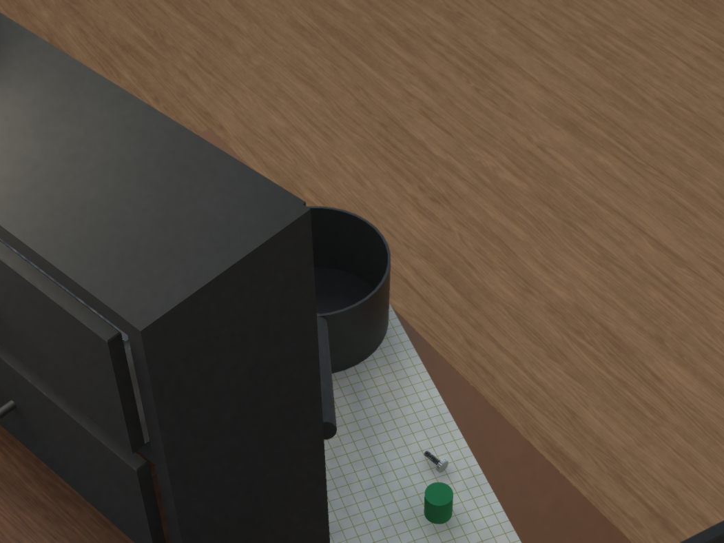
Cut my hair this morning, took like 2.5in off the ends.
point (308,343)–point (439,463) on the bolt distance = 13.3in
